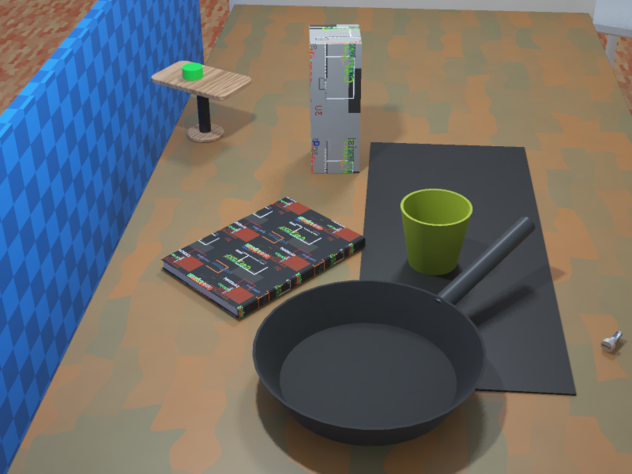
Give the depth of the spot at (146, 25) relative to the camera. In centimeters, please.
162.6
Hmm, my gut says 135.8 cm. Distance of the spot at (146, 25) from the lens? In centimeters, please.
162.6
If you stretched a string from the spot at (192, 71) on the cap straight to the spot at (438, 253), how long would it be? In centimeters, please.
51
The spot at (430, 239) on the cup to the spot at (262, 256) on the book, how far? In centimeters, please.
20.9
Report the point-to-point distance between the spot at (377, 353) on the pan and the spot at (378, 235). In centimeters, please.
24.3
